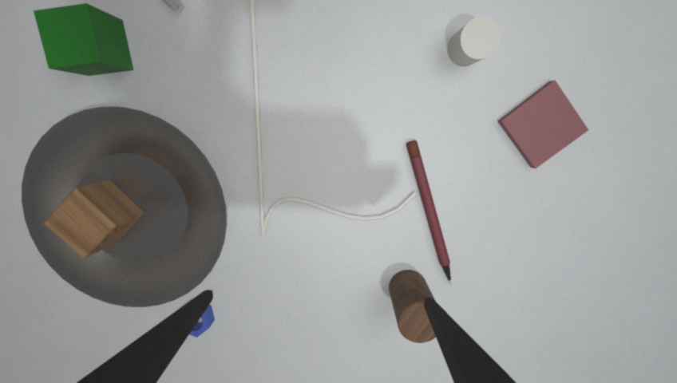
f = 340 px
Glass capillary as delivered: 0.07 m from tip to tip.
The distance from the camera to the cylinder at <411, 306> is 0.24 m.
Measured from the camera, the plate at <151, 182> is 0.28 m away.
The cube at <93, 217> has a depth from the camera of 0.25 m.
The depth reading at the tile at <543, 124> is 0.26 m.
